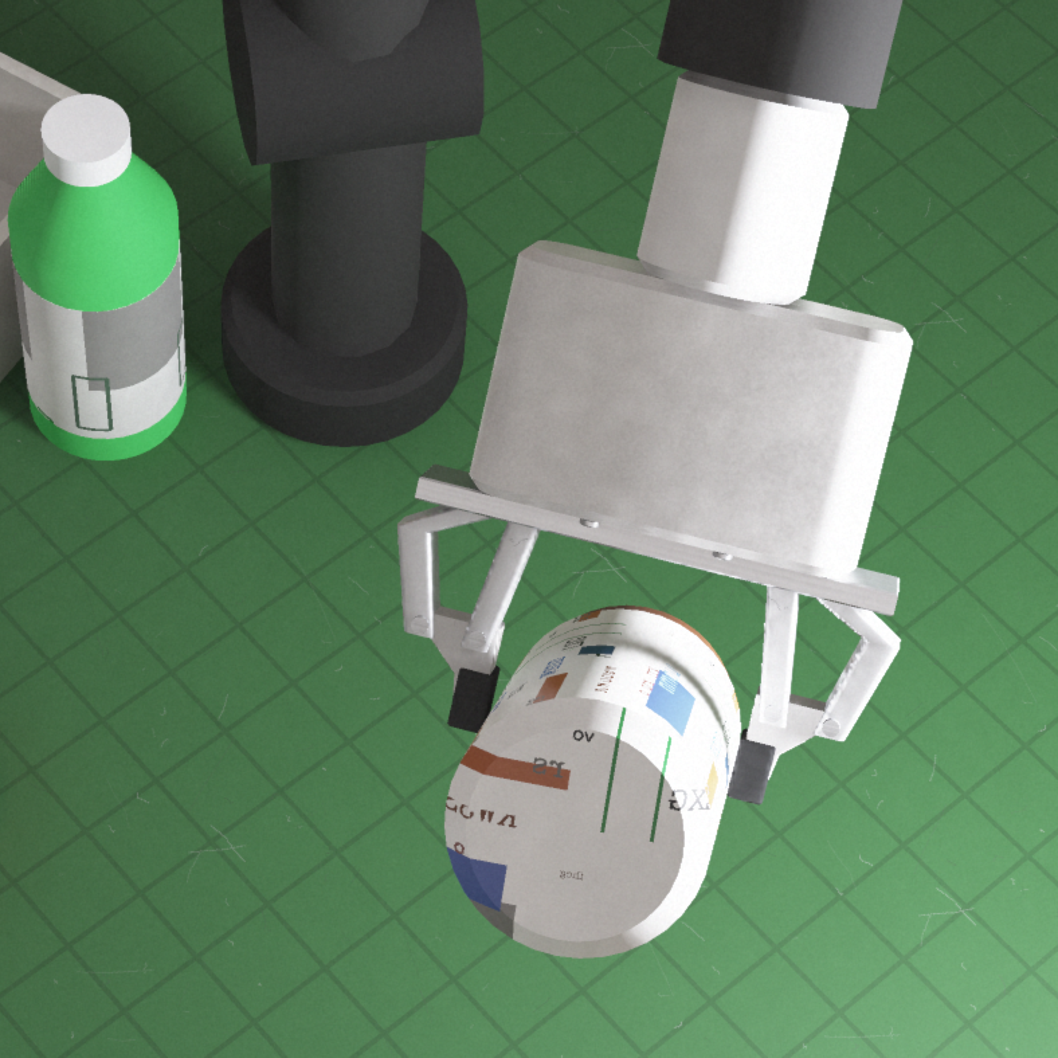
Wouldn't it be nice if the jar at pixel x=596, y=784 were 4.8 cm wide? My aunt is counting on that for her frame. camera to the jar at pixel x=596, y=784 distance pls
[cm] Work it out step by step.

True size ≈ 6.1 cm
Edges: (470, 746), (719, 813)
Size in pixels = √((719 − 470)² + (813 − 746)²) = 258 px
Focal length ≈ 3170 px
Depth = focal length × true size ÷ size in pixels = 3170 × 6.1 ÷ 258 = 74.9 cm
